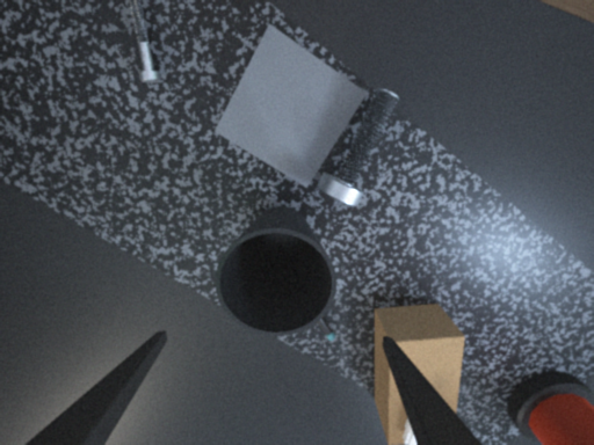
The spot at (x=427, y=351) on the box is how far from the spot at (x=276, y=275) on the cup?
15 cm

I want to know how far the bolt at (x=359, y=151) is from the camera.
23.4 cm

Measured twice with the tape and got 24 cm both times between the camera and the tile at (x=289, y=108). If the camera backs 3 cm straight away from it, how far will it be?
27 cm

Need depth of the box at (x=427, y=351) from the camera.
25.8 cm

